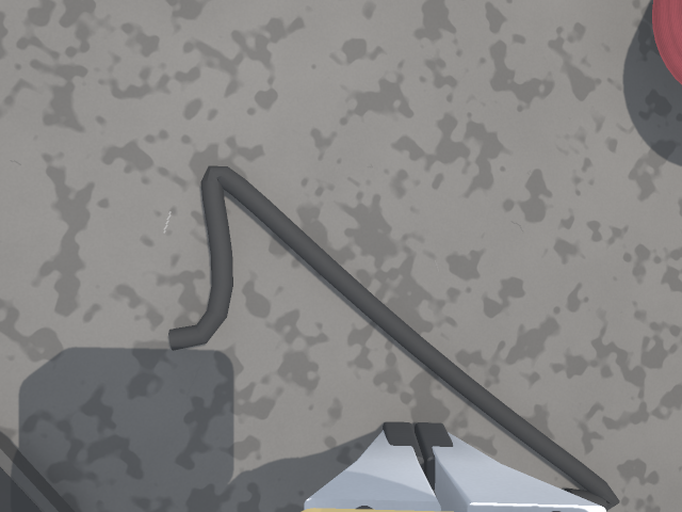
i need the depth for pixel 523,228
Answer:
about 15.7 cm
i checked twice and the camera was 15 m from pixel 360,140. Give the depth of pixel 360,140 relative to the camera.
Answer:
I think there's been a mix-up: it looks like 14.7 cm, not 15 m.
